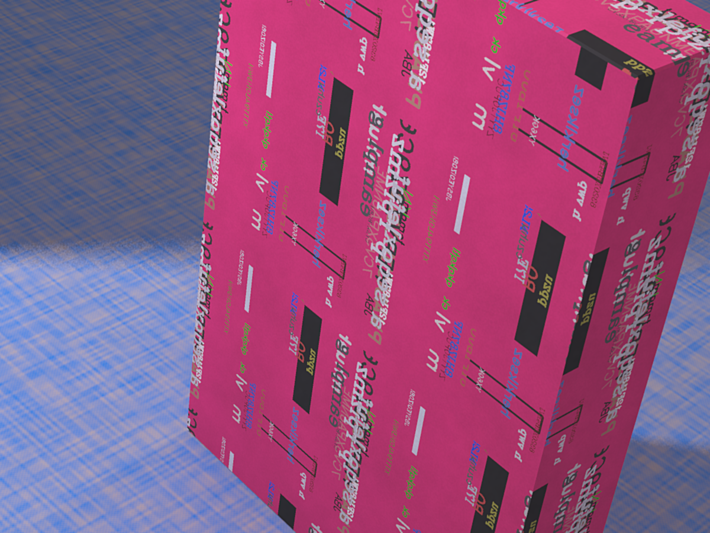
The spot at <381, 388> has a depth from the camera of 61.9 cm.
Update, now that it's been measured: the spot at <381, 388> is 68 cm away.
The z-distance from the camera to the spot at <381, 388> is 68 cm.
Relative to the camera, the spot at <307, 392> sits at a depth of 72.4 cm.
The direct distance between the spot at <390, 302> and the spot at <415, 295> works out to 1.7 cm.
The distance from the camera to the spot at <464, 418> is 64.4 cm.
